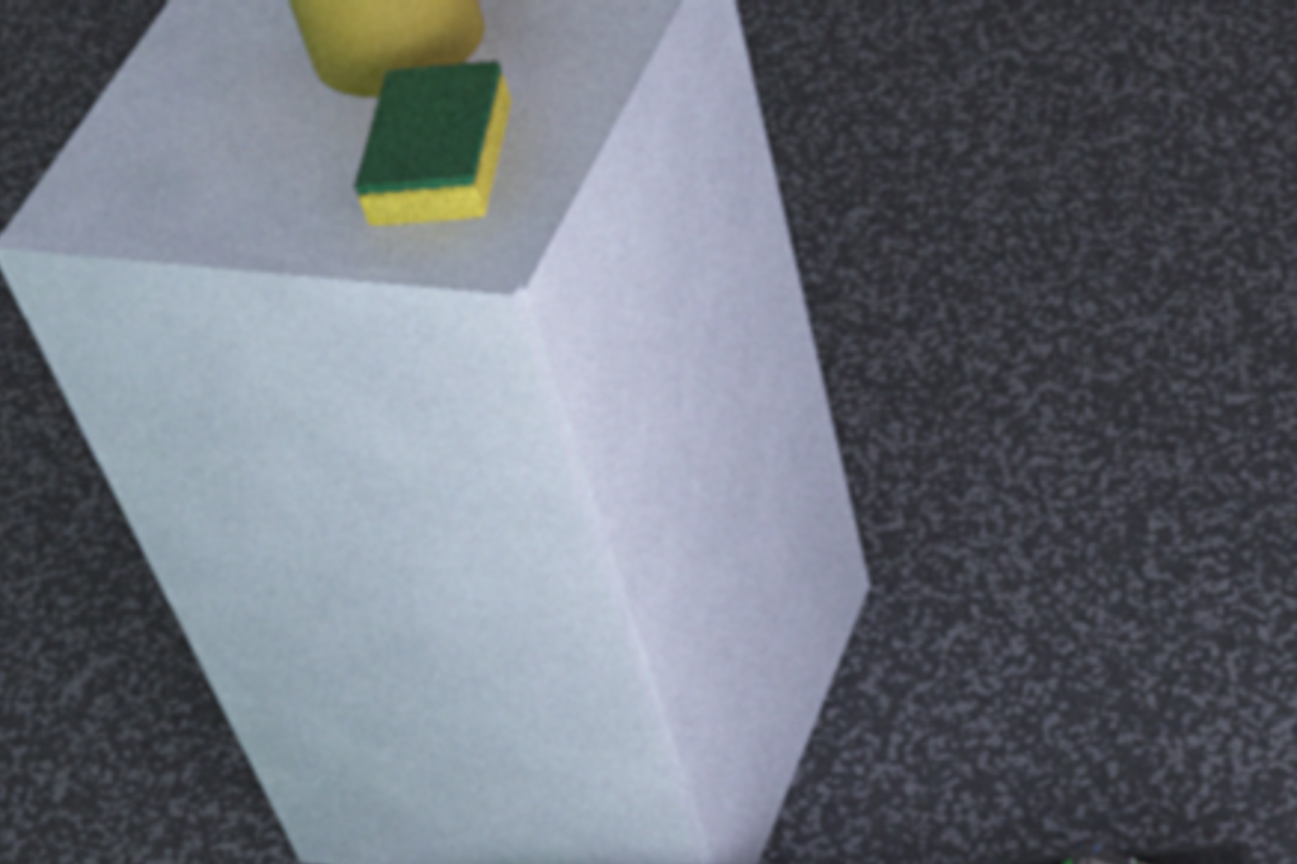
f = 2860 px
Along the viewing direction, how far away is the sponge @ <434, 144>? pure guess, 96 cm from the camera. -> 133 cm
